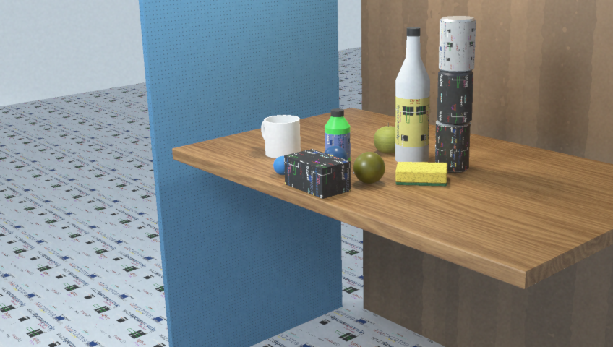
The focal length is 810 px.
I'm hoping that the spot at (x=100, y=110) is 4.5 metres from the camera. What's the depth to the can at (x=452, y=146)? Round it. 1.7 metres
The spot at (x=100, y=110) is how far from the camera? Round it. 5.6 metres
